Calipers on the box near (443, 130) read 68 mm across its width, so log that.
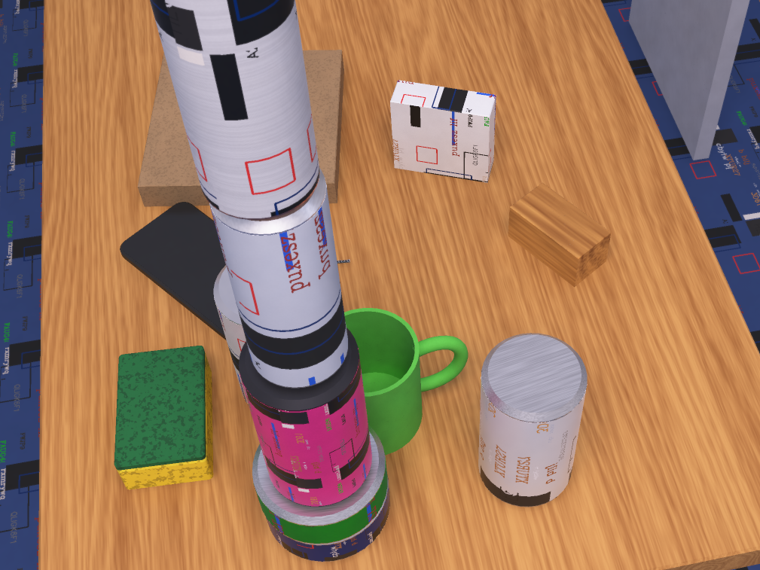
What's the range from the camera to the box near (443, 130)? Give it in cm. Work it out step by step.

True size = 6.8 cm, as given
Endpoints: (391, 123), (494, 139)
Size in pixels = √((494 − 391)² + (139 − 123)²) = 104 px
Focal length ≈ 1110 px
Depth = focal length × true size / size in pixels = 1110 × 6.8 / 104 = 72.6 cm
